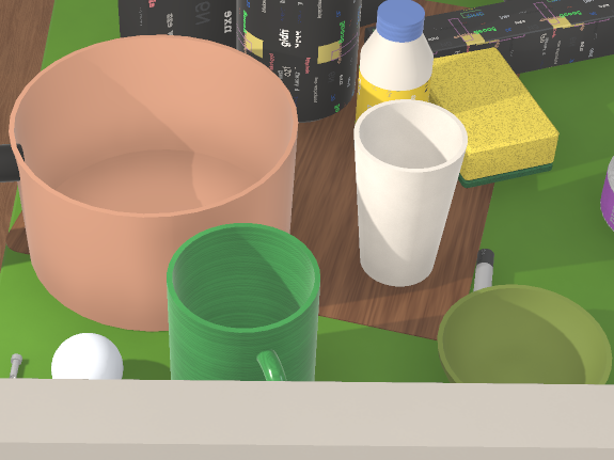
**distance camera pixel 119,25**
About 1.061 m

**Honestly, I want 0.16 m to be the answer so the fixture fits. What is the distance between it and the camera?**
About 1.061 m

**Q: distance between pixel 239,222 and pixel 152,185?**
About 0.143 m

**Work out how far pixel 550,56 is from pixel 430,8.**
About 0.111 m

